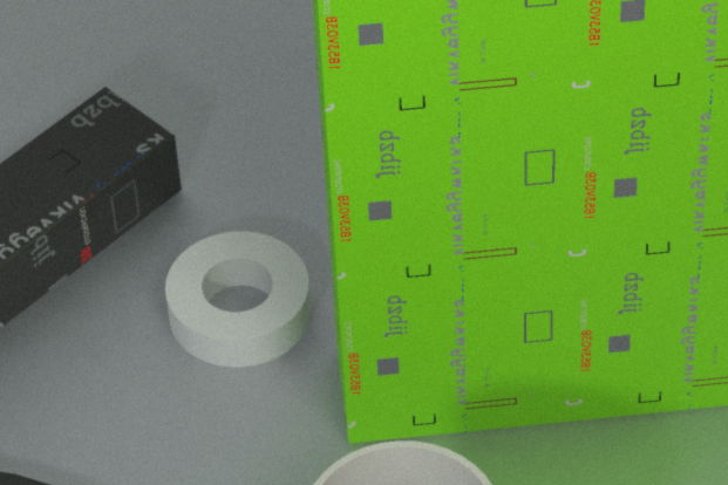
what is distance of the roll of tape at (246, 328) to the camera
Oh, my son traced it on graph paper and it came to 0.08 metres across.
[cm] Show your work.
True span = 8.0 cm (as stated)
Edge pixels: (167, 299), (310, 299)
Span in the image = 310 - 167 = 143 px
Focal length ~ 3190 px
Distance from the camera = focal length * true span / span in the image = 3190 * 8.0 / 143 = 178.5 cm
